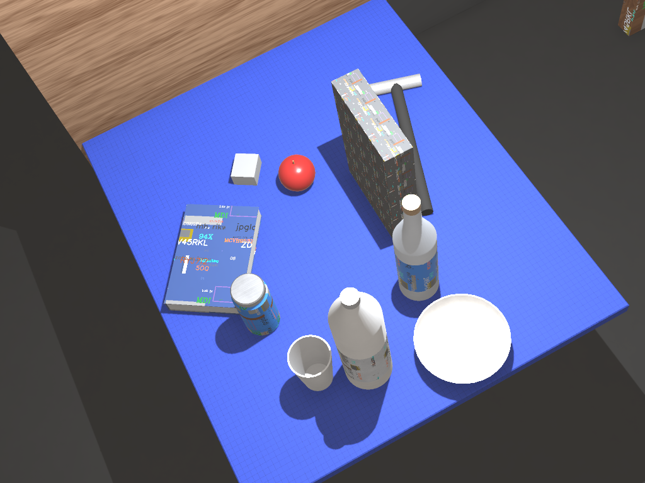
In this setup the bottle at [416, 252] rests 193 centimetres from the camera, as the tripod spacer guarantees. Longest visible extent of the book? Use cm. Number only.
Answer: 30
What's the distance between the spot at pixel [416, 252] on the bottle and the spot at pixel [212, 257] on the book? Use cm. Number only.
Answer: 59
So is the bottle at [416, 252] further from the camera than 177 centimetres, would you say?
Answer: Yes
